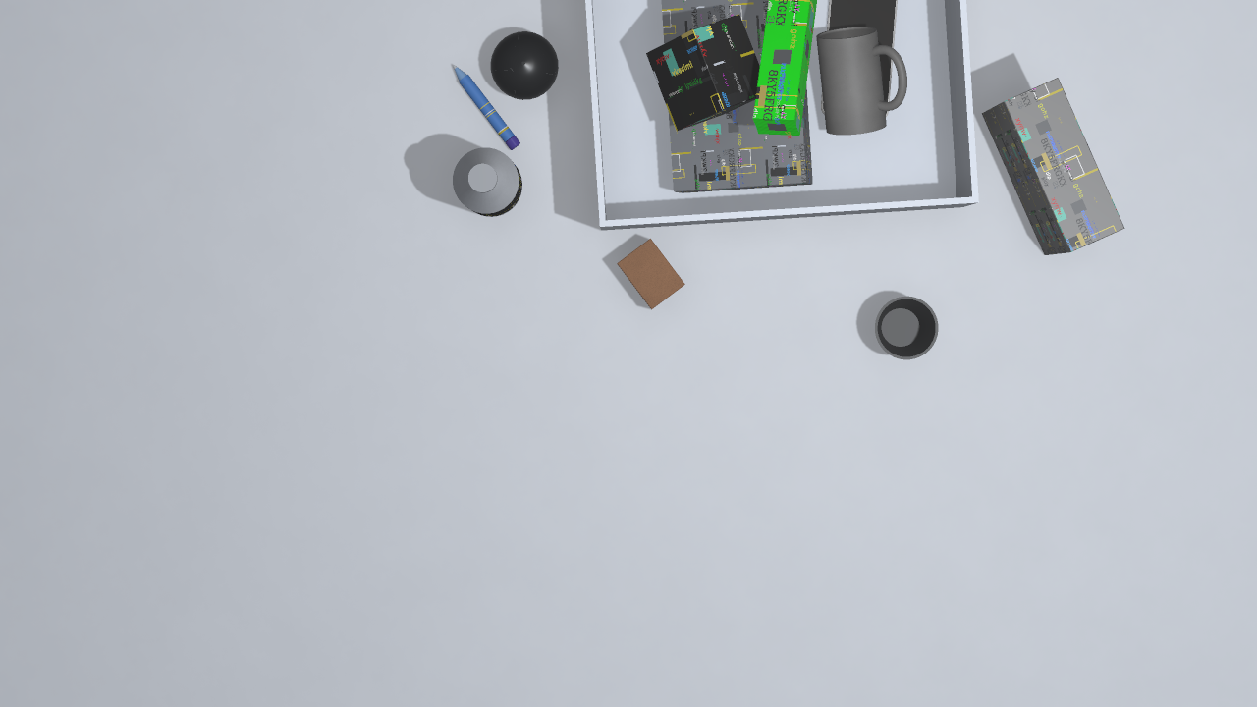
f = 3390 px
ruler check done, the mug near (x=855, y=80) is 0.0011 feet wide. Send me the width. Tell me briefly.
That 0.0011 feet doesn't fit this picture. I'd estimate 0.3 feet.
